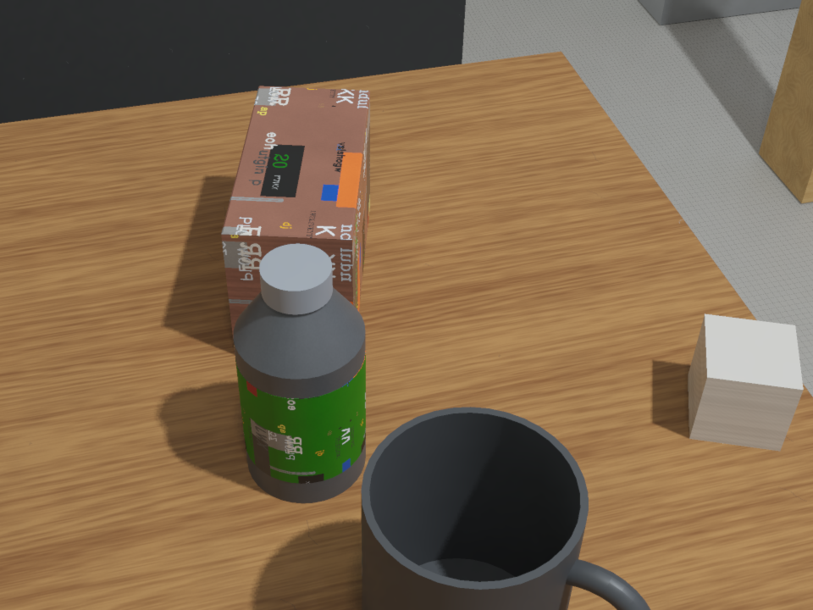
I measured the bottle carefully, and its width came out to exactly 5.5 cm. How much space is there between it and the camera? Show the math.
Real span ≈ 5.5 cm (given)
Opposite edges: (237, 373), (365, 373)
Apparent span = 365 − 237 = 128 px
Focal length ≈ 1140 px
Depth = focal length × real span / apparent span = 1140 × 5.5 / 128 = 49.0 cm
